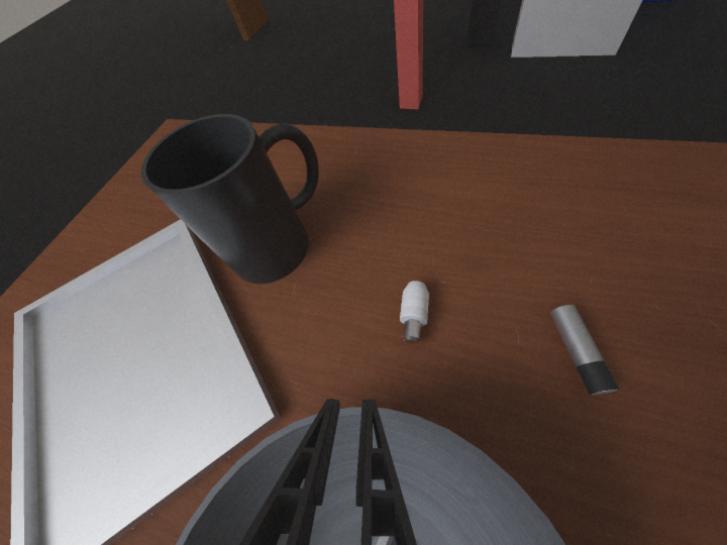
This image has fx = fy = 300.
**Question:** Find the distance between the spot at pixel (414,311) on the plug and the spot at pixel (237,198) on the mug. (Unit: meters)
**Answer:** It comes to 0.127 m.

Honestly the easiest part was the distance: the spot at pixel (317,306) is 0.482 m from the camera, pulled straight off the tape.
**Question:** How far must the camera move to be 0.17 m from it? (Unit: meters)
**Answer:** It works out to 0.312 m.

